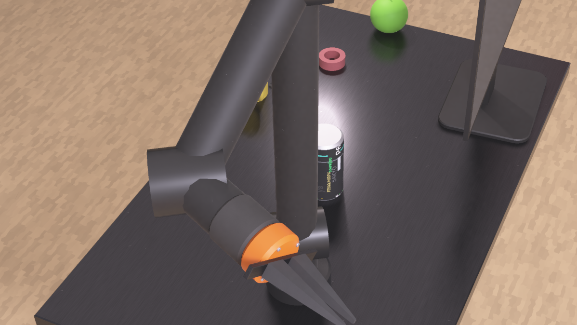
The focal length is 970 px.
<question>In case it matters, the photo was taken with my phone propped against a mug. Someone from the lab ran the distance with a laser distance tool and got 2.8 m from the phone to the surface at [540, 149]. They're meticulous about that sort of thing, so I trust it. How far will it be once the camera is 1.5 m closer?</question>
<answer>1.3 m</answer>
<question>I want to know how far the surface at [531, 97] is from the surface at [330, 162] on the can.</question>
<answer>0.475 m</answer>
